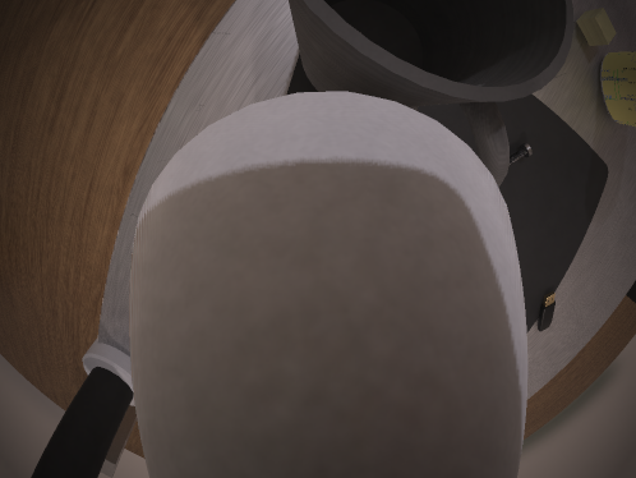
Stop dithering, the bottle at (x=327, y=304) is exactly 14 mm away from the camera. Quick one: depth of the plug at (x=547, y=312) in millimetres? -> Roughly 195 mm.
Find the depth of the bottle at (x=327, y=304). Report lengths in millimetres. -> 14 mm.
